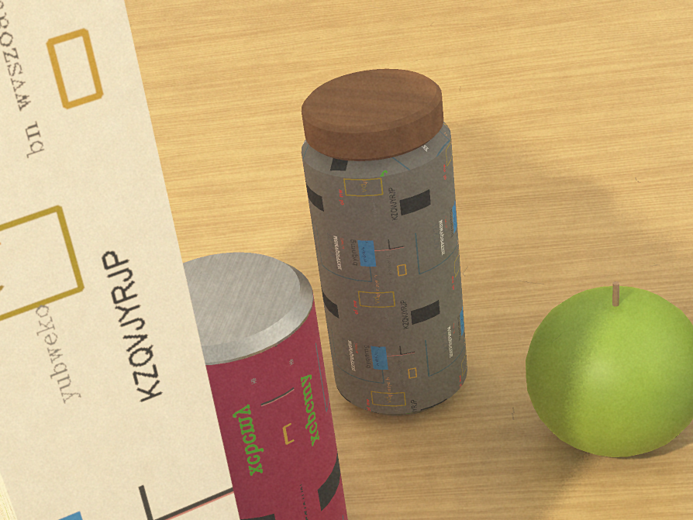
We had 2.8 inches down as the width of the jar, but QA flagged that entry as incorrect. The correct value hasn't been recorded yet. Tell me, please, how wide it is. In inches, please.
about 2.3 inches

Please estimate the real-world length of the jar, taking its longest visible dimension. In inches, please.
about 5.9 inches

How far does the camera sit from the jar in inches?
about 19.4 inches

